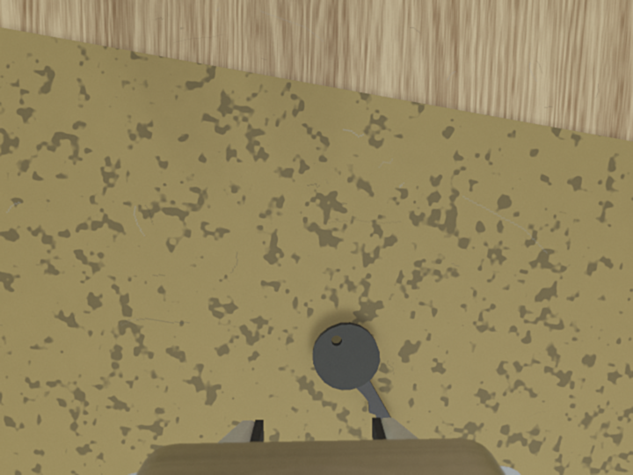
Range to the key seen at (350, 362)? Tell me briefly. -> About 202 millimetres.
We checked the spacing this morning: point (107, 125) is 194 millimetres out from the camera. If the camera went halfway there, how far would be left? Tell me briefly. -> That would be 97 millimetres.
